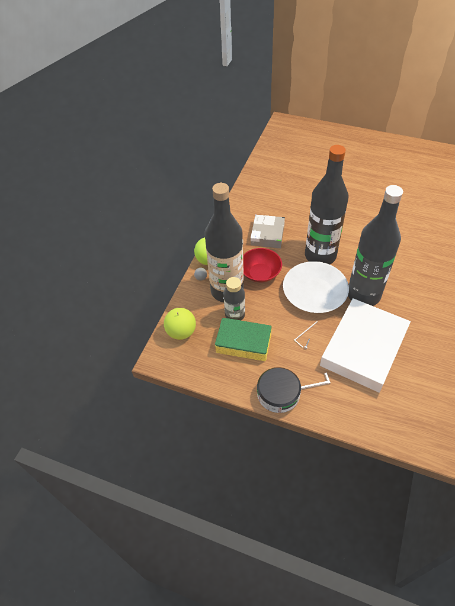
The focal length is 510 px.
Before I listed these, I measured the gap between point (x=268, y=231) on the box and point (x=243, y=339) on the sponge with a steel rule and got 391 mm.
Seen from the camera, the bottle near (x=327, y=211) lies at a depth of 1315 mm.
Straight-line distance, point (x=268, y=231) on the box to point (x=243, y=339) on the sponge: 391 mm.
